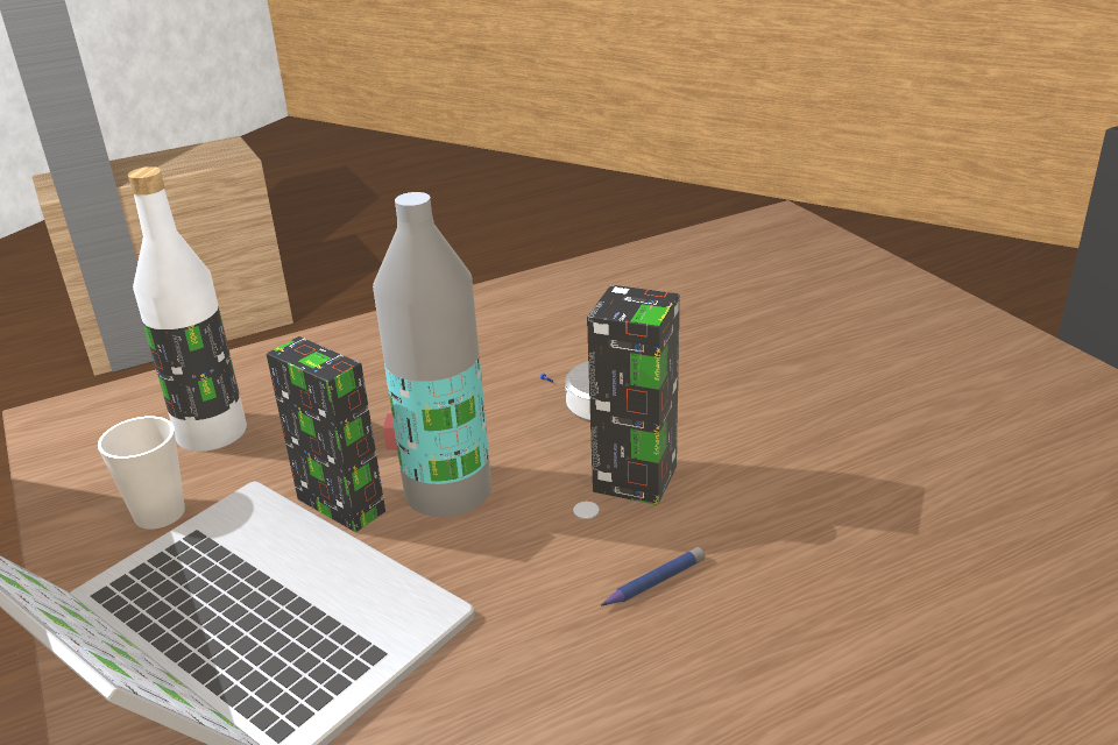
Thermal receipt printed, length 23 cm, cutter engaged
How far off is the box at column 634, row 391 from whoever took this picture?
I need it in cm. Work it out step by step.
Real size ≈ 20.8 cm
Opposite edges: (630, 498), (634, 287)
Apparent size = sqrt((634 - 630)^2 + (498 - 287)^2) = 211 px
Focal length ≈ 1060 px
Distance = focal length * real size / apparent size = 1060 * 20.8 / 211 = 104.5 cm
